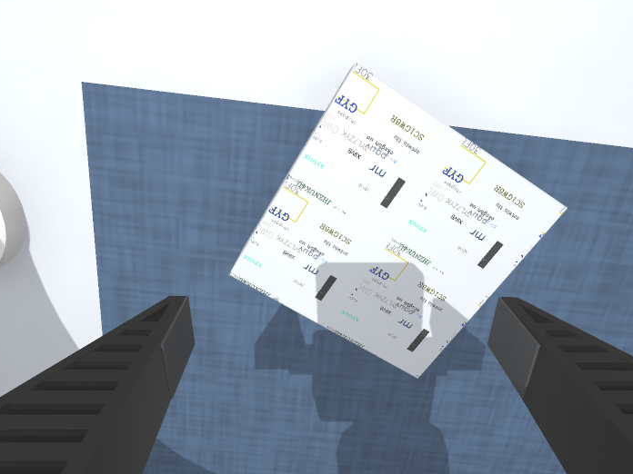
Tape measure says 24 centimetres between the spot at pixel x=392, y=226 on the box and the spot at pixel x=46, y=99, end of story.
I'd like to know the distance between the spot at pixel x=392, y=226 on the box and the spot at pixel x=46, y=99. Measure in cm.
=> 24 centimetres.
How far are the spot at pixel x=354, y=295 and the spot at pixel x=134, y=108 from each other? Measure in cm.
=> Approximately 18.9 centimetres.
